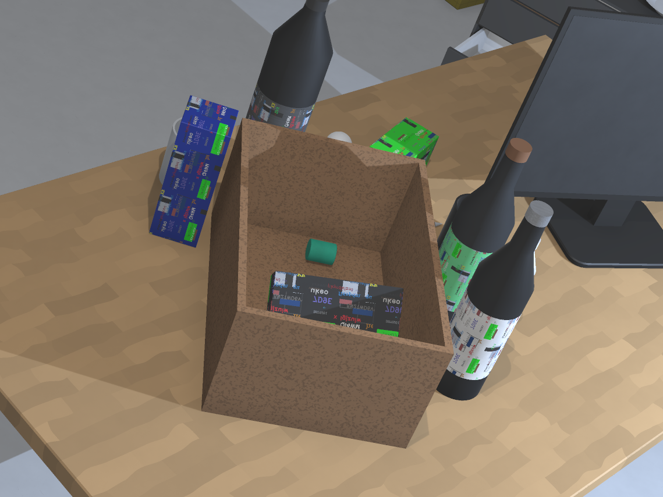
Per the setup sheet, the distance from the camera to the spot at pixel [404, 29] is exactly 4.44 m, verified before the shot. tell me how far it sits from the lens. 4.44 m
